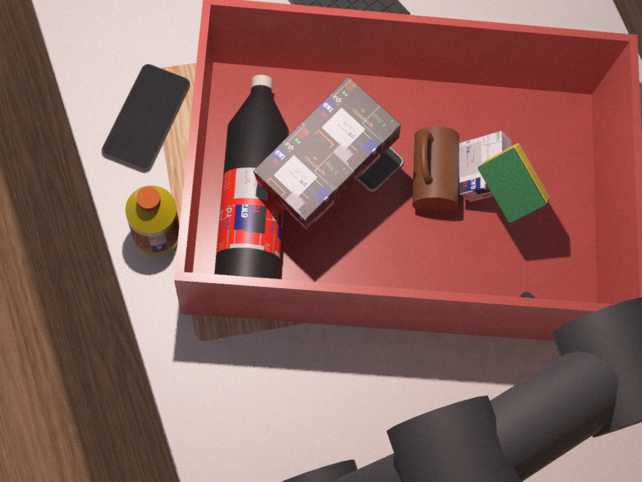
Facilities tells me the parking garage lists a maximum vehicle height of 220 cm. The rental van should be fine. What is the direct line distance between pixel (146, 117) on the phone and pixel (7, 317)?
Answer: roughly 102 cm
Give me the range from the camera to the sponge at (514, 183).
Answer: roughly 144 cm
